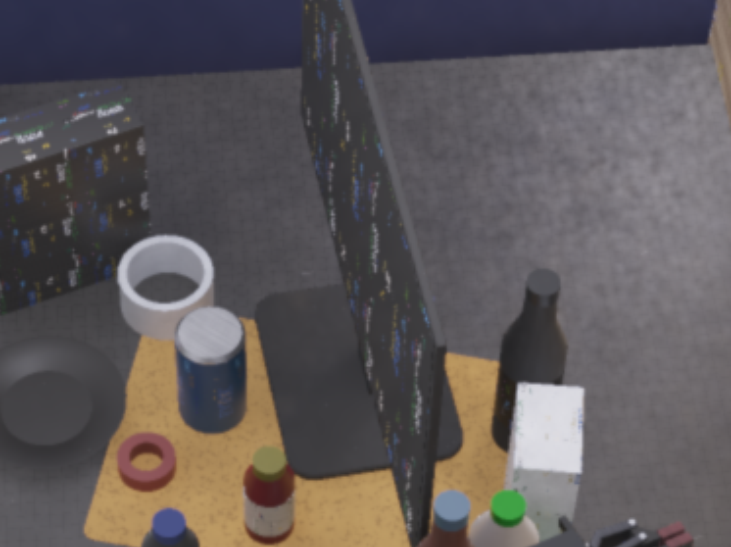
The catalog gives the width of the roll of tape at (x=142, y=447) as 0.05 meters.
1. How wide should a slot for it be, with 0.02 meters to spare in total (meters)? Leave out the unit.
0.07
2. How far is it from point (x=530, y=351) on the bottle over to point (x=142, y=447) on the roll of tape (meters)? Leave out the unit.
0.36
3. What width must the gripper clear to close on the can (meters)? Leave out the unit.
0.06
